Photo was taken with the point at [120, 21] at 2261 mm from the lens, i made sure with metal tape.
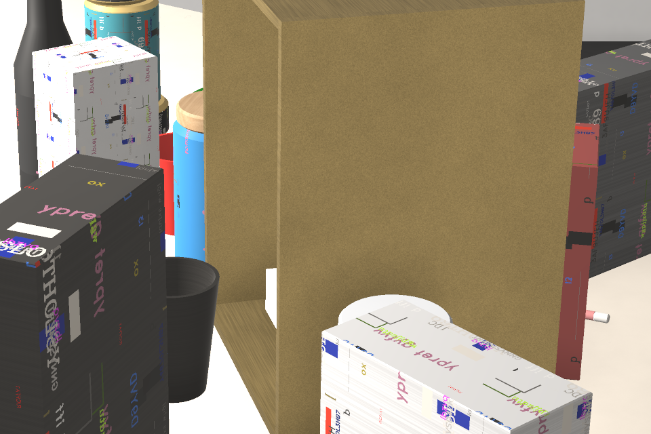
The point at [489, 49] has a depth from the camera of 1522 mm.
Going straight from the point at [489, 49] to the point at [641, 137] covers 489 mm.
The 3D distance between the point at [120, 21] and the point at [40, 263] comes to 996 mm.
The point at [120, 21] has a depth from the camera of 2261 mm.
